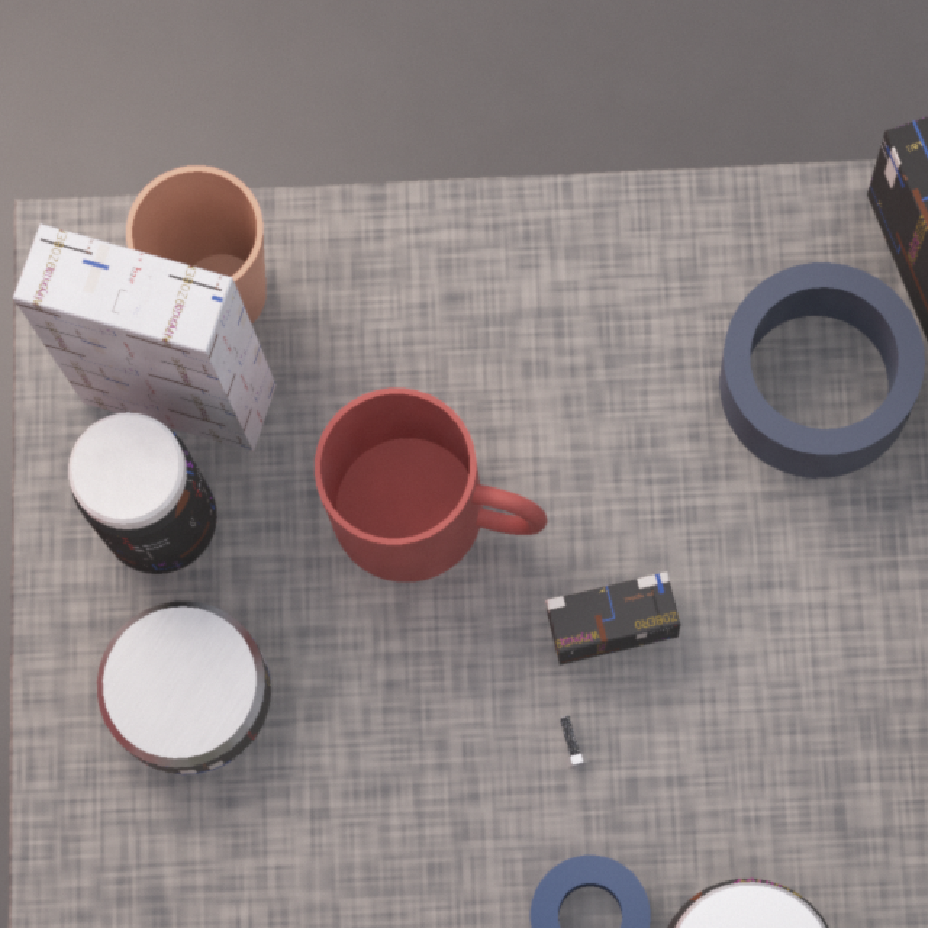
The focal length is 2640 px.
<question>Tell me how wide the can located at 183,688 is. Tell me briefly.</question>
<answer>Roughly 0.3 feet.</answer>
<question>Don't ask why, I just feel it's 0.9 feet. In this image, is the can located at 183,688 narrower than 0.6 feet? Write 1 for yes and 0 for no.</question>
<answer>1</answer>
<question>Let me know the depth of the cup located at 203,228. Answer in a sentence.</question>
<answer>Its depth is about 4.5 feet.</answer>
